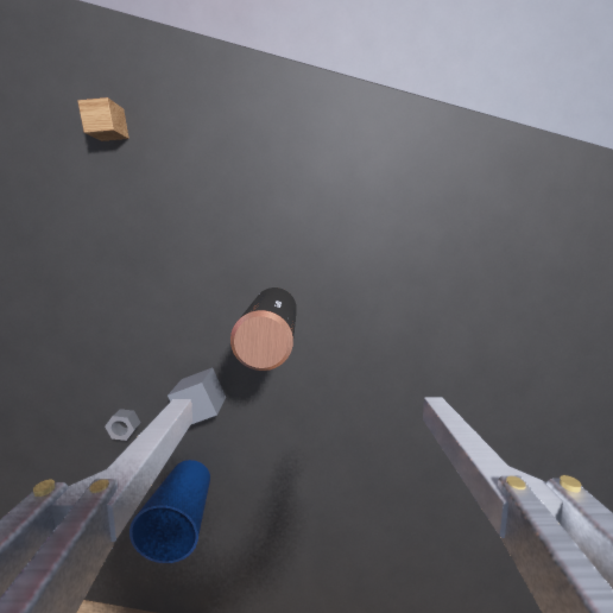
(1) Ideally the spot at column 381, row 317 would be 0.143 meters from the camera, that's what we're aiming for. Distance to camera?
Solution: 0.404 meters.
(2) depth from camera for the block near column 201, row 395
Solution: 0.378 meters.
